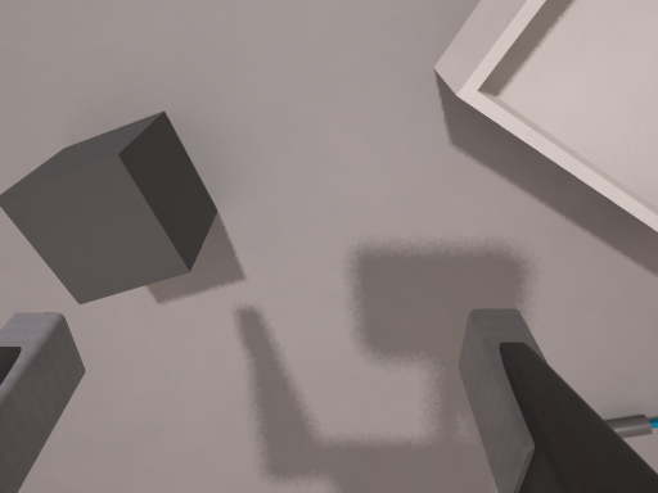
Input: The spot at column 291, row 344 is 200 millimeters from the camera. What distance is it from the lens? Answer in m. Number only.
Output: 0.2
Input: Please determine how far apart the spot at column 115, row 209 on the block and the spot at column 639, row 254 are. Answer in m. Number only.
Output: 0.178
